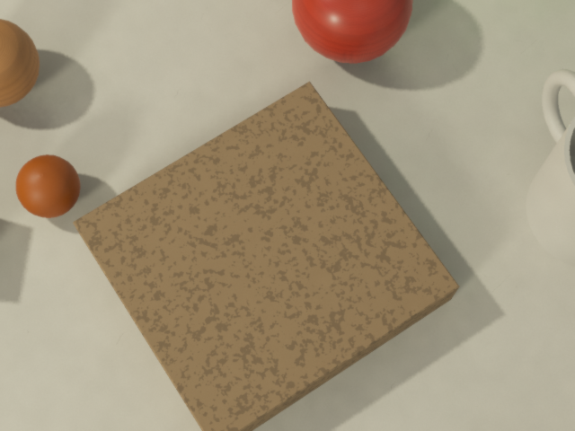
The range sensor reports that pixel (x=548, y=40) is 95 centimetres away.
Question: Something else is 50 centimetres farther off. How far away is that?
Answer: 145 centimetres

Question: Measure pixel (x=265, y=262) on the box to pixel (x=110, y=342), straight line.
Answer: 14.7 centimetres

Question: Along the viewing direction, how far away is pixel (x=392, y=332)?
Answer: 82.7 centimetres

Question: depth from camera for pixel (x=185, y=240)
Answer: 83.9 centimetres

